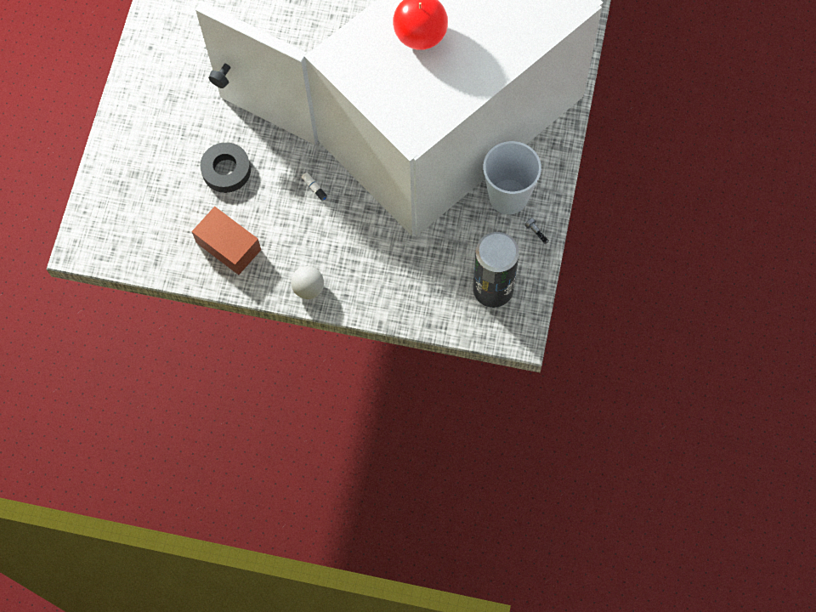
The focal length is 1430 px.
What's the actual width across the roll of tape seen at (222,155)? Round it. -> around 6 cm
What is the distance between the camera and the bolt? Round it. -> around 189 cm
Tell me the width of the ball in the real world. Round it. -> around 4 cm
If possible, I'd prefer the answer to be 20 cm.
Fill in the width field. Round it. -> around 4 cm
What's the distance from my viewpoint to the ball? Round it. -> around 183 cm
